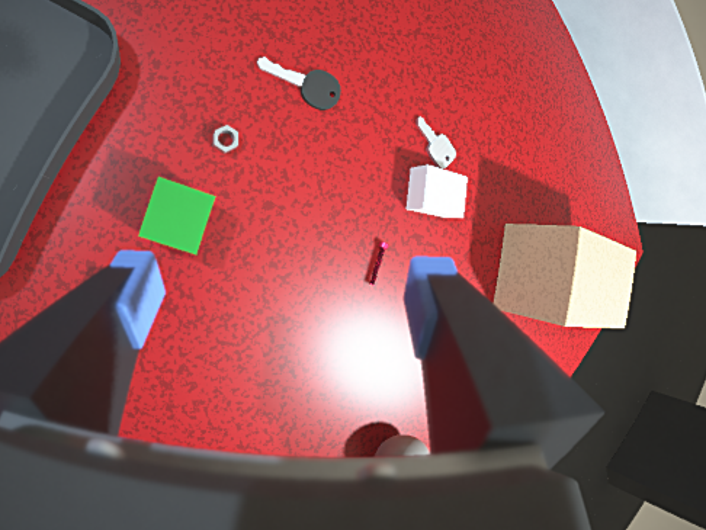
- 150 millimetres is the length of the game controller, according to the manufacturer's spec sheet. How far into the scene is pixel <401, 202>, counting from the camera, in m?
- Around 0.255 m.
